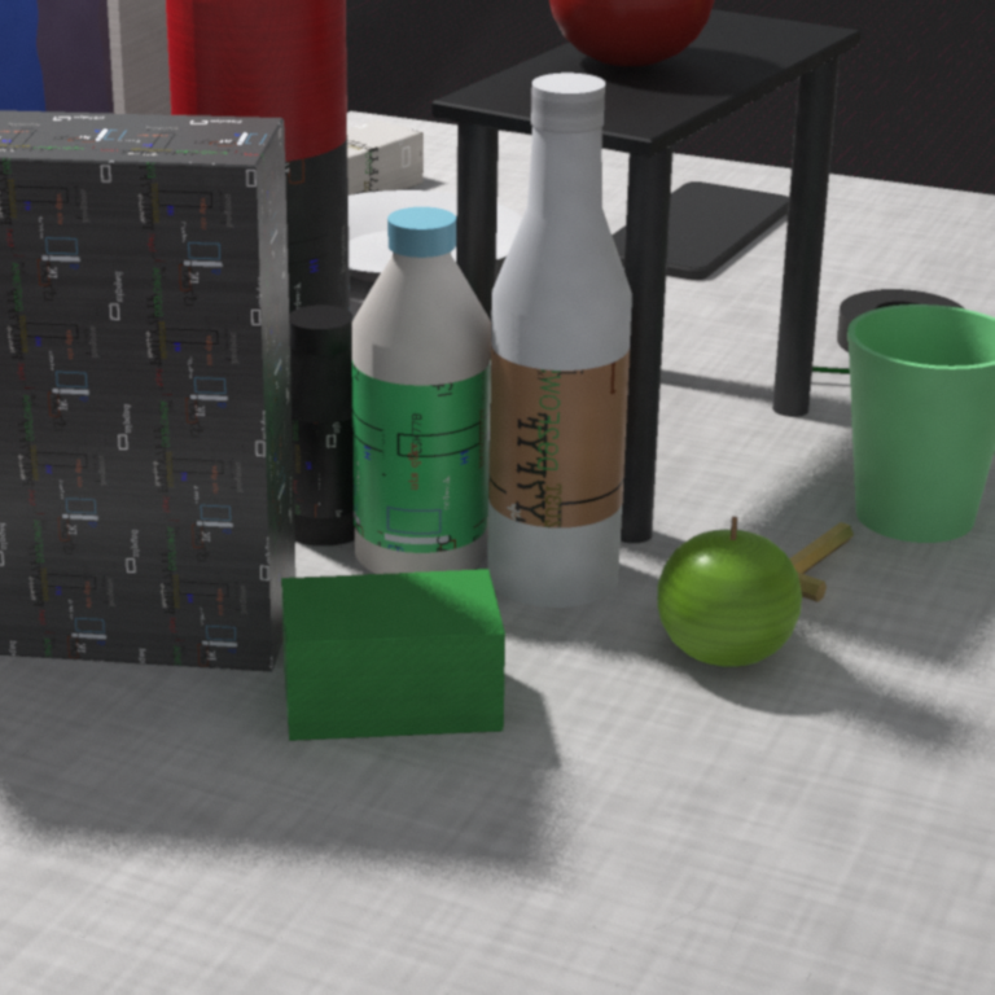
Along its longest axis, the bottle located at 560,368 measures 23.5 centimetres.
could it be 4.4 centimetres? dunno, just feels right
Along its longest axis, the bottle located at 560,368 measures 23.5 centimetres.
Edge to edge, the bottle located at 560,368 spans 5.9 centimetres.
